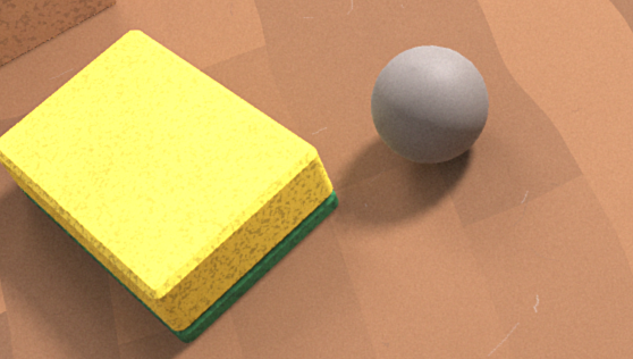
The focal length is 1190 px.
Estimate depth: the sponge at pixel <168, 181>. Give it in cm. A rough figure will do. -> 36
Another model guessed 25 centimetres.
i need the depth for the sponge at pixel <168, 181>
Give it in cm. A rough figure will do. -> 36
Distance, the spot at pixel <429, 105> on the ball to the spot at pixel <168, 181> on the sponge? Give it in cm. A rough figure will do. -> 8
